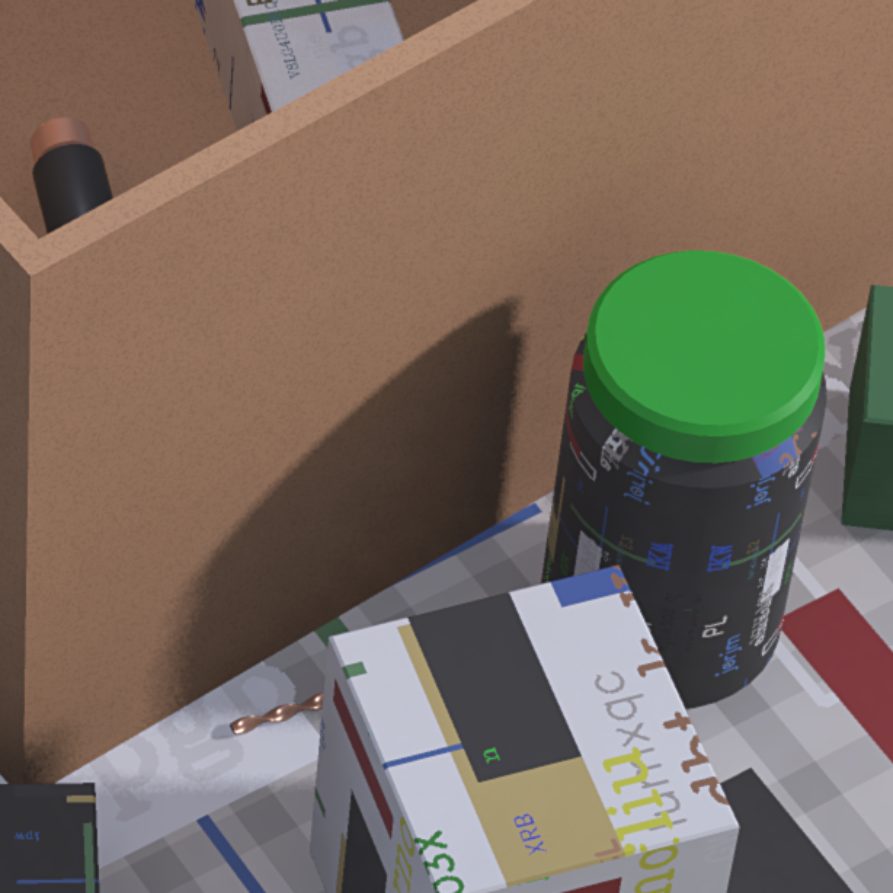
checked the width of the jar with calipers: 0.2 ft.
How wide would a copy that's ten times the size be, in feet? 2
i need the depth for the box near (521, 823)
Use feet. 4.2
